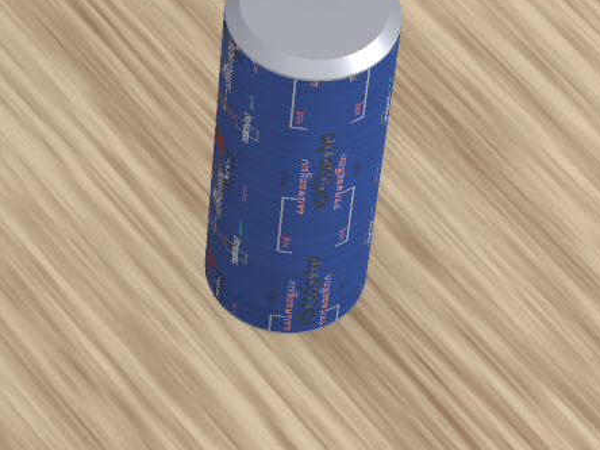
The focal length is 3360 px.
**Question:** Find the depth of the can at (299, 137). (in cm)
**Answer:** 100.9

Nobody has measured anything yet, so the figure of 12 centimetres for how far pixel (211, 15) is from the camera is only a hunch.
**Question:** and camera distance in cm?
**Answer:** 117.5

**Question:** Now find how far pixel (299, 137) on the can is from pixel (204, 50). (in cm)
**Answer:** 16.3

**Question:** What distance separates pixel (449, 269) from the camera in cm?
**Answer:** 111.3

